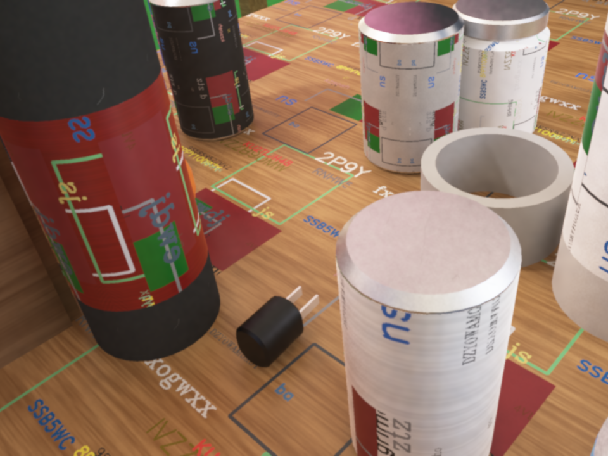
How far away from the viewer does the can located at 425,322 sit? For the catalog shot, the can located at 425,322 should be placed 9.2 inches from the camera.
7.6 inches.

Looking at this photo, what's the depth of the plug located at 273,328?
12.6 inches.

